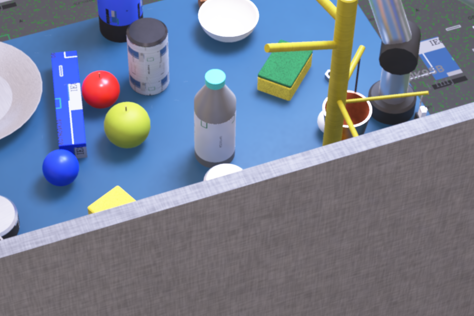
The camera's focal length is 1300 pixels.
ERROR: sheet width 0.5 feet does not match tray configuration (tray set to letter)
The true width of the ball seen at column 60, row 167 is 0.2 feet.
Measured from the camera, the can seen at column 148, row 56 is 6.8 feet away.
